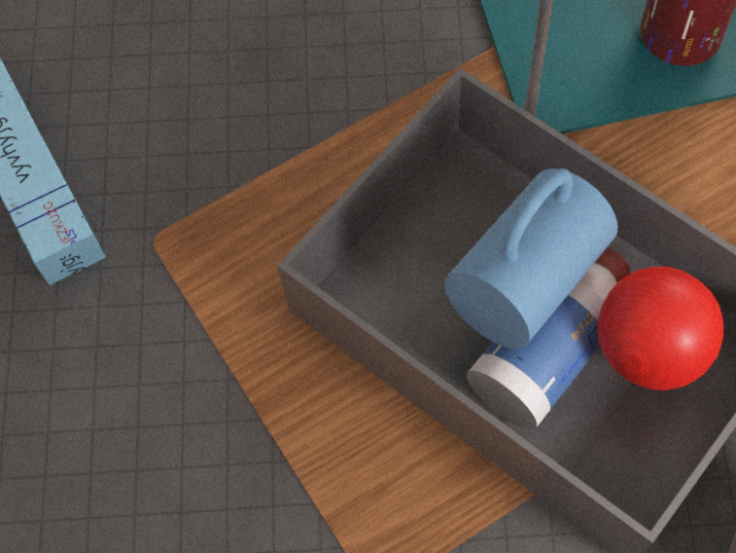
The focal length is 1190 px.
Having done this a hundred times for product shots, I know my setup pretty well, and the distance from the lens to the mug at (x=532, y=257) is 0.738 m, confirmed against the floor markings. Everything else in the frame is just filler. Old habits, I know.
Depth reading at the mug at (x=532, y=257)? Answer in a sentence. It's 0.738 m away.
